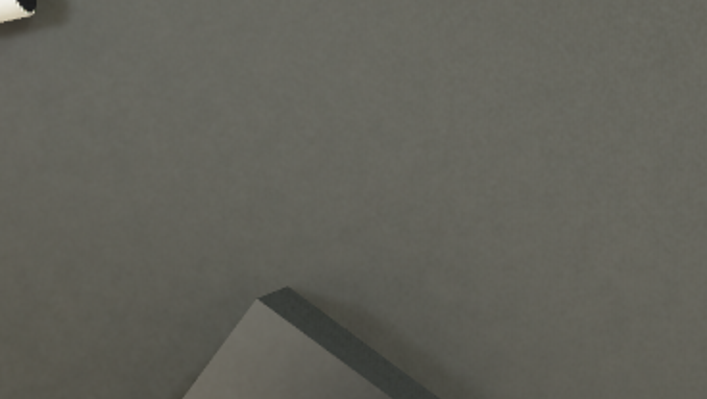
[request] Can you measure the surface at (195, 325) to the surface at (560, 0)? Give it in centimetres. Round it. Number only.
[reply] 9
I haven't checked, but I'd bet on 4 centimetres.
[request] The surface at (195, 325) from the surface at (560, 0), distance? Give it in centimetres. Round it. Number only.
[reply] 9
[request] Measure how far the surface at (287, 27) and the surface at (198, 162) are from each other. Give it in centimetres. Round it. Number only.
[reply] 3
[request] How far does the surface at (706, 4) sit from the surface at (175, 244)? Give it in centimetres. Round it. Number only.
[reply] 11
